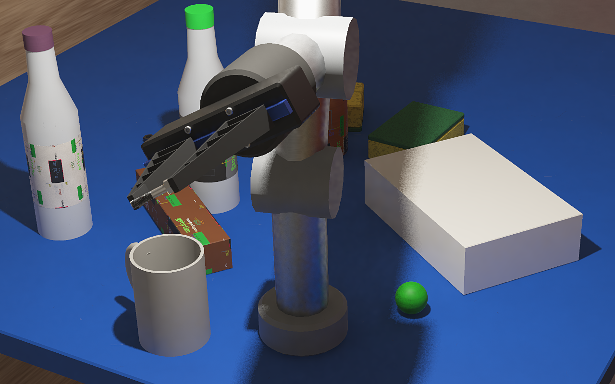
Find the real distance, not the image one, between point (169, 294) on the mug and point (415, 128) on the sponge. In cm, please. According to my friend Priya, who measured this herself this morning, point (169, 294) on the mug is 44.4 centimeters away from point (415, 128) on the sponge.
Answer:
44.4 centimeters.
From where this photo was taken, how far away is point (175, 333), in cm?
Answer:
Around 104.3 centimeters.
